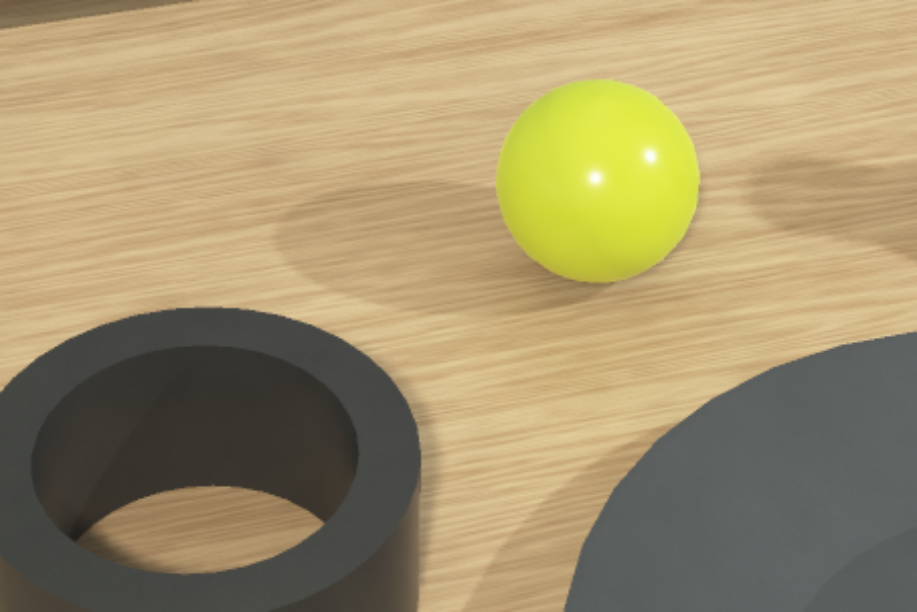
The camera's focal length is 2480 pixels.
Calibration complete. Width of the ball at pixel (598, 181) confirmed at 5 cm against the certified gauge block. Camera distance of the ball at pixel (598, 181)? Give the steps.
Physical span: about 5.0 cm (as stated)
Opposite edges: (525, 109), (668, 253)
Span in the image = sqrt((668 - 525)^2 + (253 - 109)^2) = 203 px
Distance from the camera = focal length * physical span / span in the image = 2480 * 5.0 / 203 = 61.1 cm
